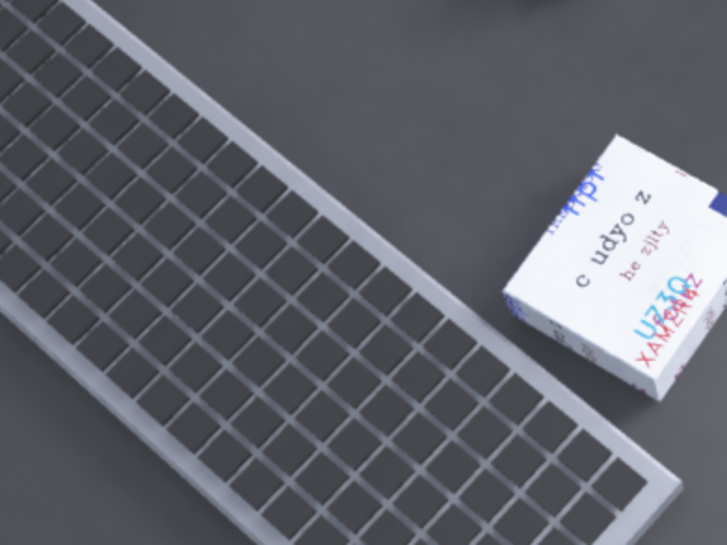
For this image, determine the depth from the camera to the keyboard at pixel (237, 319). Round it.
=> It's about 78 centimetres away.
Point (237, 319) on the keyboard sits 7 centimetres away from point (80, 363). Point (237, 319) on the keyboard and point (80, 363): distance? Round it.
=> I get 7 centimetres.
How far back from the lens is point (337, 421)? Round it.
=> The camera is 76 centimetres from point (337, 421).
